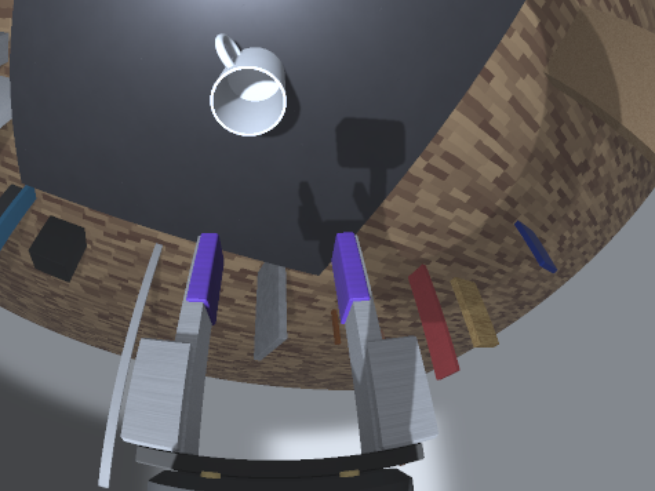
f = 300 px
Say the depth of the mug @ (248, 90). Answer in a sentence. That's 35.5 centimetres.
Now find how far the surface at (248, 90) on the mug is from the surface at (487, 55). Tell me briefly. approx 37.3 centimetres
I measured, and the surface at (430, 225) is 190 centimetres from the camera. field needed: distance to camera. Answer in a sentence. It's 190 centimetres, as stated.
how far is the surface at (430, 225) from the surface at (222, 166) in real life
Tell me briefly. Straight line: 169.1 centimetres.
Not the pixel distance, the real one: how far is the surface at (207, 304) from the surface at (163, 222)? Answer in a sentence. I get 50.8 centimetres.
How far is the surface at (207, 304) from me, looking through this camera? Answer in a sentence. The depth is 10.1 centimetres.
